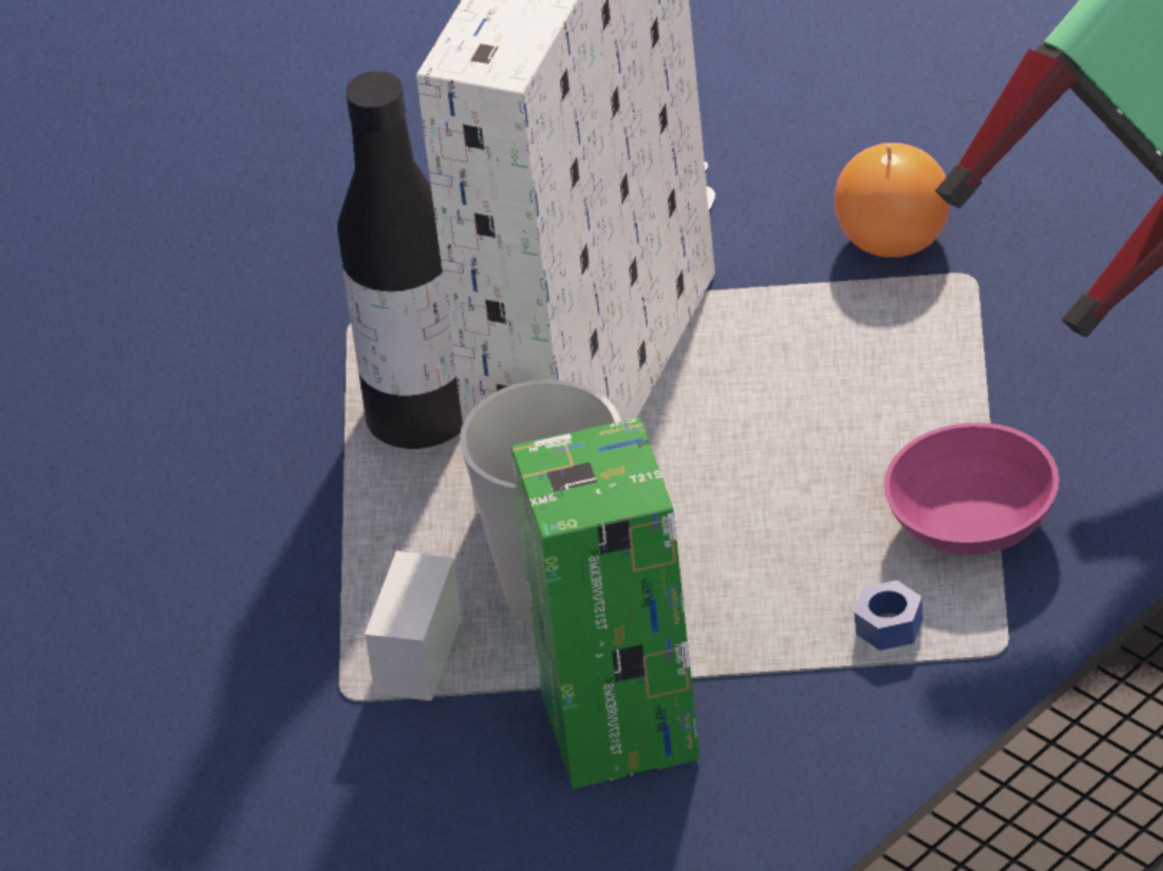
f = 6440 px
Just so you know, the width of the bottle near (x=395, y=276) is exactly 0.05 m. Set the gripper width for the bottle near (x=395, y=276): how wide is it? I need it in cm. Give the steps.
True size: about 5.0 cm (from the question)
There's nothing to calculate: the width is 5.0 cm.
